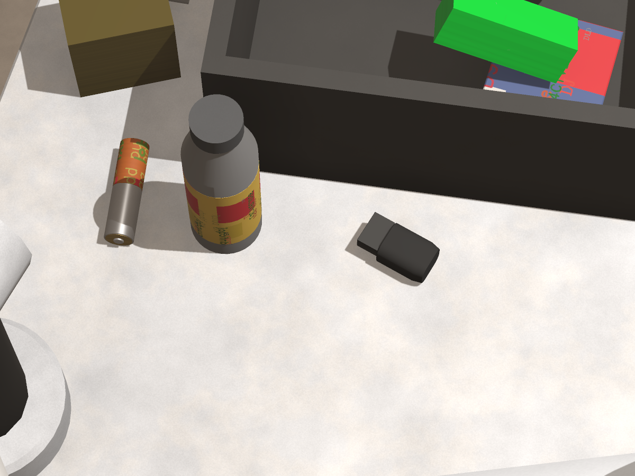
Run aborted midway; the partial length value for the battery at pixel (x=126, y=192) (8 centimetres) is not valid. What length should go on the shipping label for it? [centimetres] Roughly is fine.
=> 7 centimetres
